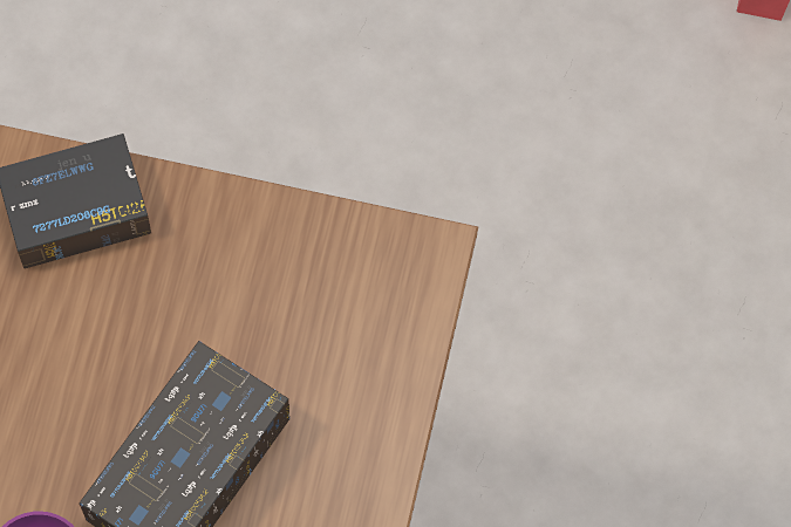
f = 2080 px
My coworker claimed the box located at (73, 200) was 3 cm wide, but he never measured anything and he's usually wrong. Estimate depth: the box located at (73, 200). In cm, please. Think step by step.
Real span ≈ 11.7 cm
Endpoints: (9, 218), (137, 183)
Apparent span = √((137 - 9)² + (218 - 183)²) = 133 px
Distance = focal length × real span / apparent span = 2080 × 11.7 / 133 = 183.0 cm
